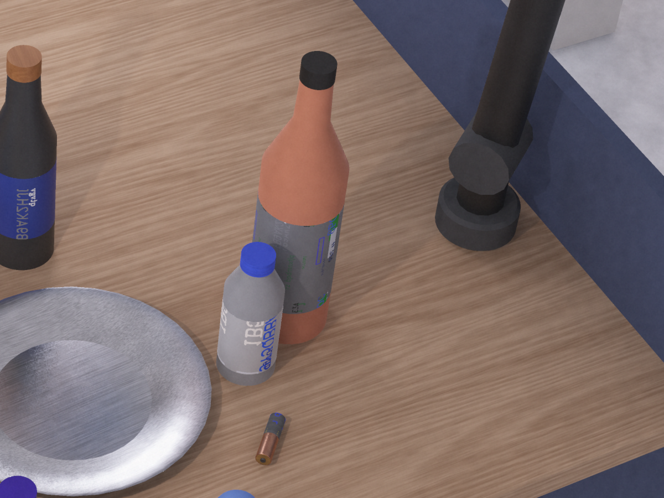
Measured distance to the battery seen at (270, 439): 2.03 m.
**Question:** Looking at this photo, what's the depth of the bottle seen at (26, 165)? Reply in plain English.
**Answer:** That's 2.07 m.

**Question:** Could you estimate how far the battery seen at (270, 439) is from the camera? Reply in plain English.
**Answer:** 2.03 m.

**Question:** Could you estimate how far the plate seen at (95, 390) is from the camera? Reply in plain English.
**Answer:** It's 2.06 m away.

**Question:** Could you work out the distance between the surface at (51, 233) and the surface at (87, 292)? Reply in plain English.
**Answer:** It comes to 0.08 m.

